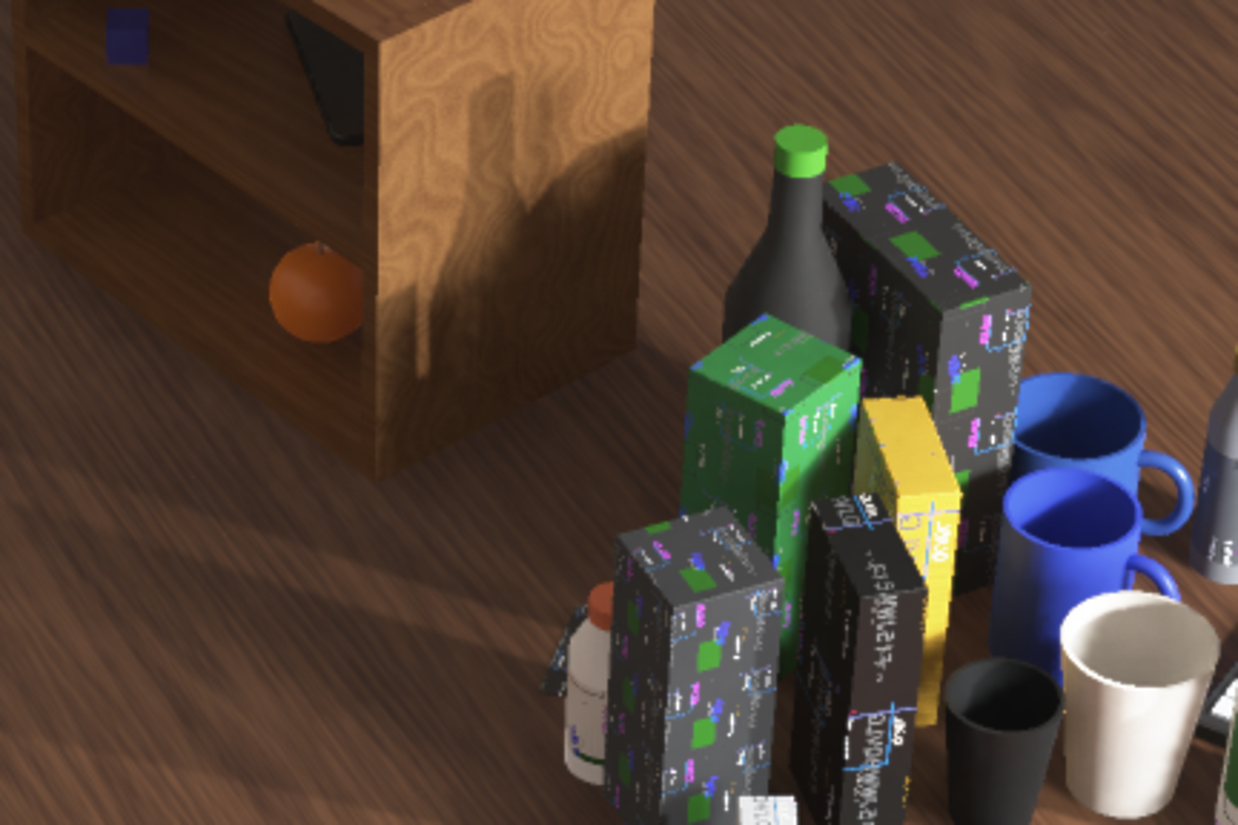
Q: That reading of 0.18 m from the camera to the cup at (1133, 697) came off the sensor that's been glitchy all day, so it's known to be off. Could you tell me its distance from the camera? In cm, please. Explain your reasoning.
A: True size ≈ 7.5 cm
Edge pixels: (1067, 706), (1202, 706)
Size in the image = 1202 - 1067 = 135 px
Focal length ≈ 4630 px
Distance from the camera = focal length · true size / size in the image = 4630 · 7.5 / 135 = 257.2 cm
